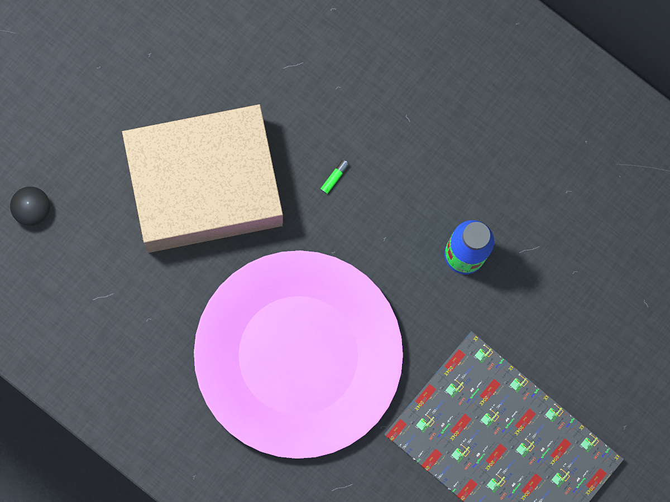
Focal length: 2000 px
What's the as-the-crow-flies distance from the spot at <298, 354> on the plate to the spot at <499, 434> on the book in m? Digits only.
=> 0.25
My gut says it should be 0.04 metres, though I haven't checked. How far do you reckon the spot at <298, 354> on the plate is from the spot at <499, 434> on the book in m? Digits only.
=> 0.25
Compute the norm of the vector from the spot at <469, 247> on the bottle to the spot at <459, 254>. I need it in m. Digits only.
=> 0.03
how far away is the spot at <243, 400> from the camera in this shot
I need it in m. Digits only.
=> 2.33
